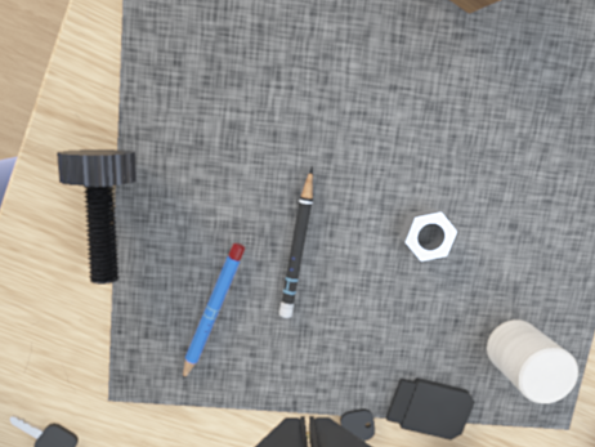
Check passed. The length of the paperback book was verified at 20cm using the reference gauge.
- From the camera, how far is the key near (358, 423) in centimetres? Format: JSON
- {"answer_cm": 34}
